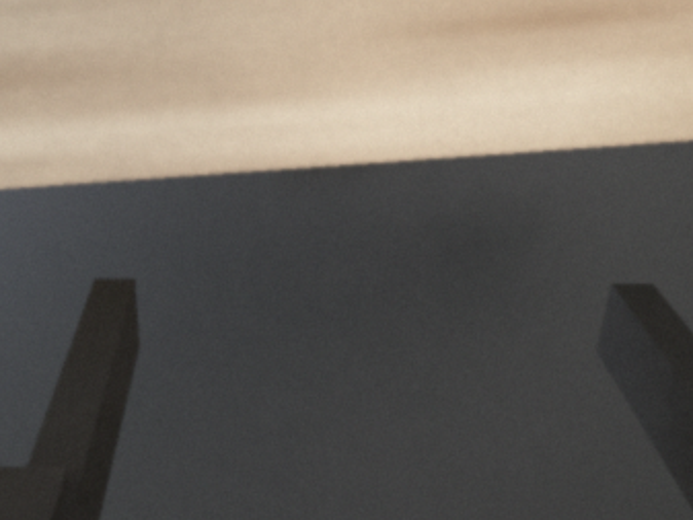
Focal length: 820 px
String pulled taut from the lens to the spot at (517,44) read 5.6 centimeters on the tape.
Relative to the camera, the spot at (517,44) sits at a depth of 5.6 centimeters.
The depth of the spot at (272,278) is 11.7 centimeters.
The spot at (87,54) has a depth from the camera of 5.3 centimeters.
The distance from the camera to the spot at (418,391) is 13 centimeters.
